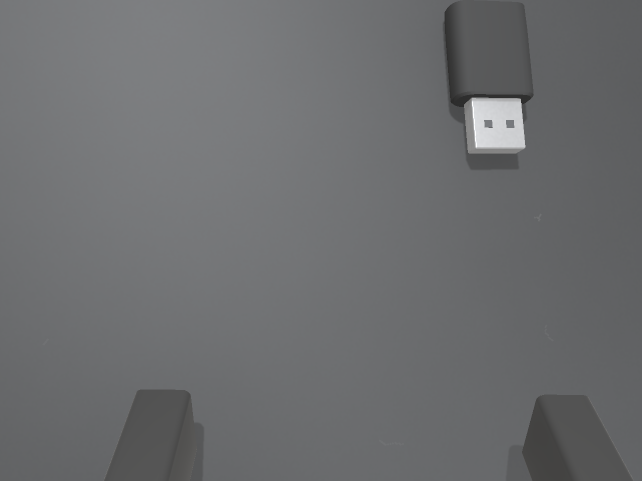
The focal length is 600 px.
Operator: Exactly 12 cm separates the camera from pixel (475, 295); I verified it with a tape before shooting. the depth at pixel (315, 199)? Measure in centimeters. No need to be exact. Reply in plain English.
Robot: The camera is 12 cm from pixel (315, 199).
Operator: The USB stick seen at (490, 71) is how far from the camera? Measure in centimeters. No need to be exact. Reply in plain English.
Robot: The depth is 12 cm.
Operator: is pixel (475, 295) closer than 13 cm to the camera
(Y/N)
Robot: Y.
